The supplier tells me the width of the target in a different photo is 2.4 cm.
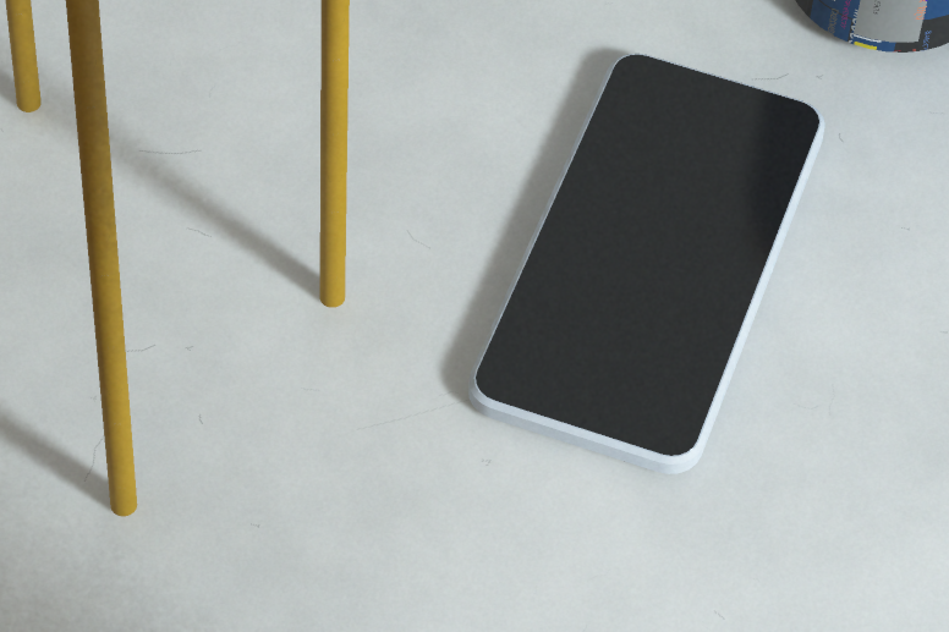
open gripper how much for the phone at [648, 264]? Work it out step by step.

Depth ≈ 95.6 cm
Opposite edges: (540, 218), (759, 302)
Apparent span = sqrt((759 - 540)^2 + (302 - 218)^2) = 235 px
Focal length ≈ 3120 px
Physical span = depth * apparent span / focal length = 95.6 * 235 / 3120 = 7.2 cm
